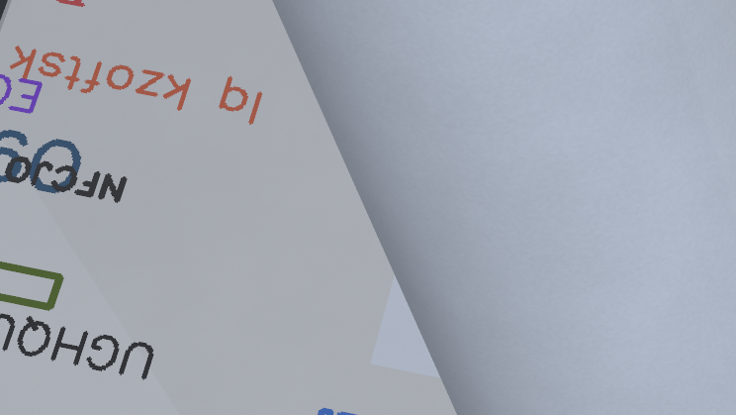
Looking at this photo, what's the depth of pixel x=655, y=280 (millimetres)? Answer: 462
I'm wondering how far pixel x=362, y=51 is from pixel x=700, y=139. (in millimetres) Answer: 55
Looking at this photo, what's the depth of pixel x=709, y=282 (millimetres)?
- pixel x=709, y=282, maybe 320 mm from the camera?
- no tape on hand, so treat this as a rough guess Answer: 470
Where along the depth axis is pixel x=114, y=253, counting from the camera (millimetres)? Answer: 962
